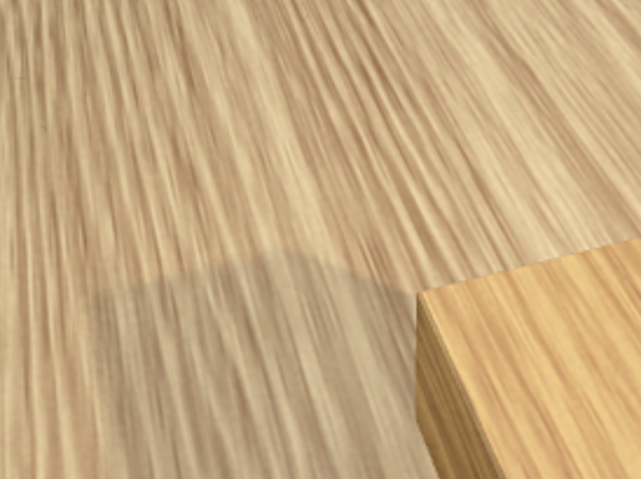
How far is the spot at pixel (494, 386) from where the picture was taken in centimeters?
Approximately 16 centimetres.
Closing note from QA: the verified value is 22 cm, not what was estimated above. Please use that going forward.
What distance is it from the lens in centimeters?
22 centimetres.
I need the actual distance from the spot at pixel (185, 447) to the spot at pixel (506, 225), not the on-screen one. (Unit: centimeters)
Approximately 16.9 centimetres.
